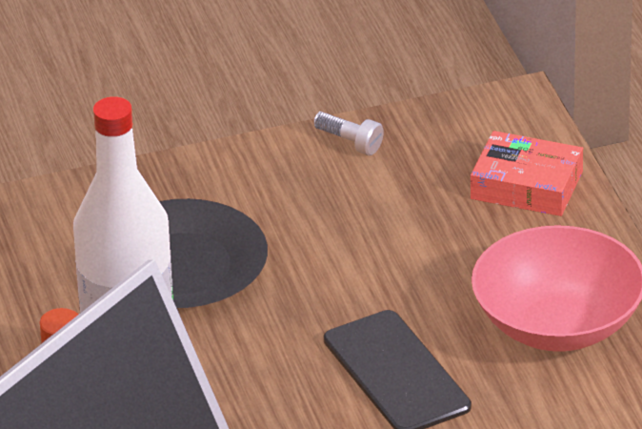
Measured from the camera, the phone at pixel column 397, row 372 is 3.43 meters away.
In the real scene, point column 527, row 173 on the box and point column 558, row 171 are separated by 0.03 meters, point to point.
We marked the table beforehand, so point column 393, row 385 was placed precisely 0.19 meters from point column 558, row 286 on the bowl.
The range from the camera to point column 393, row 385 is 3.41 meters.
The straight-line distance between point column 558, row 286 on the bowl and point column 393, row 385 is 0.19 meters.
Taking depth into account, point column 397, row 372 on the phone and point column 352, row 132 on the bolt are 0.32 meters apart.
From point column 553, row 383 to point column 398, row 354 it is 0.13 meters.
